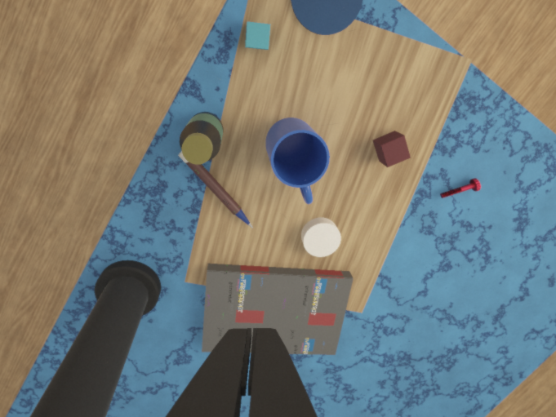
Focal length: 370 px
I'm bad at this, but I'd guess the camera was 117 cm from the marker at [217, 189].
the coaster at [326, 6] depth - 43 cm
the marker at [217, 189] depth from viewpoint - 49 cm
